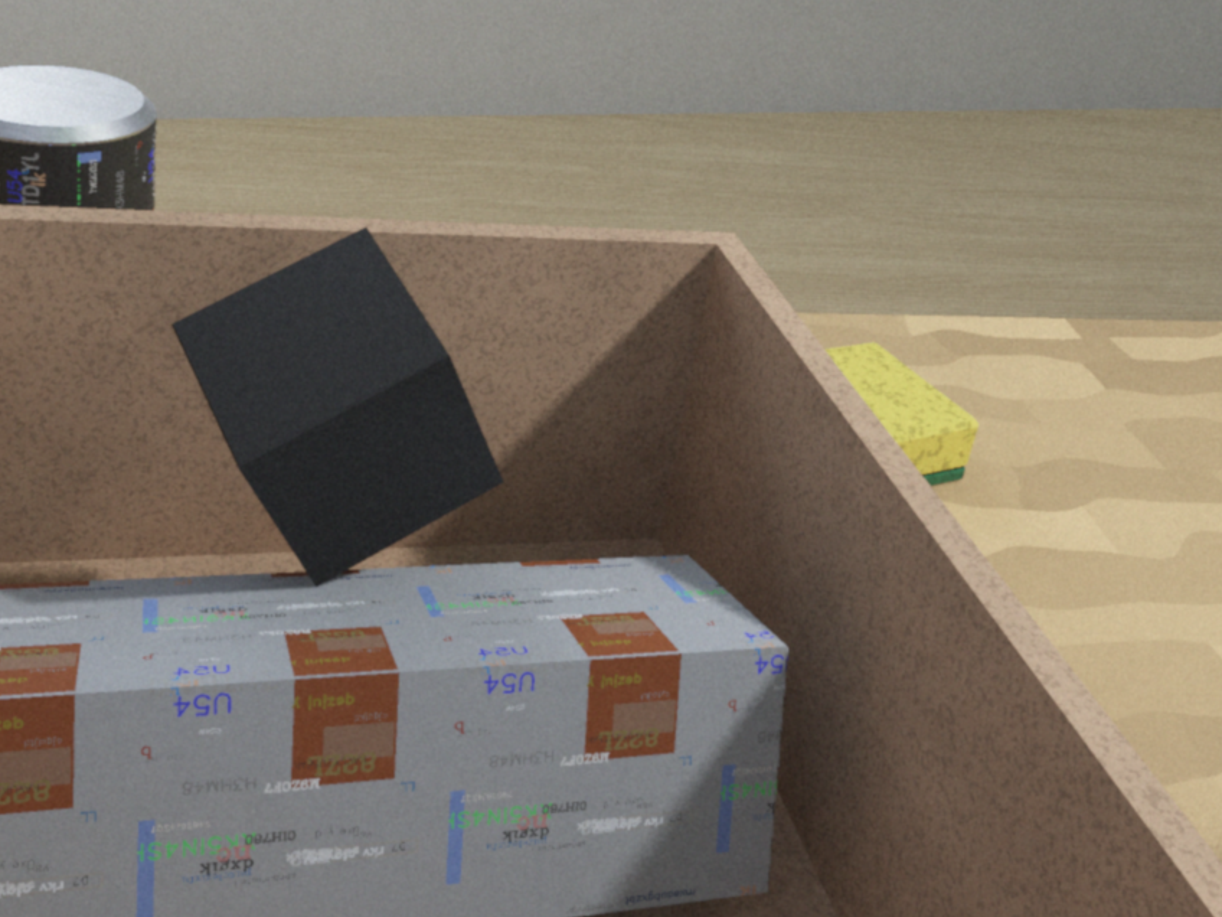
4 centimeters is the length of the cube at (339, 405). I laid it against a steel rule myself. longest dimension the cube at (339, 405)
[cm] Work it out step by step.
Real size = 4.0 cm (your figure)
No estimate is needed, so the answer is 4.0 cm.
